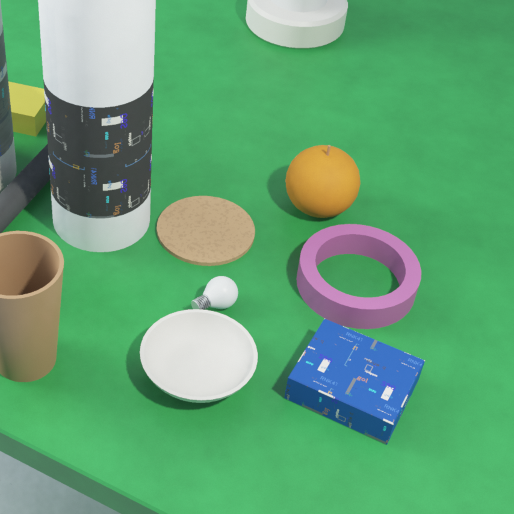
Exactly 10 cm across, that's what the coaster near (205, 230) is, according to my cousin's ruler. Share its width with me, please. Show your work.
Physical span = 10.0 cm (your figure)
No estimate is needed, so the answer is 10.0 cm.
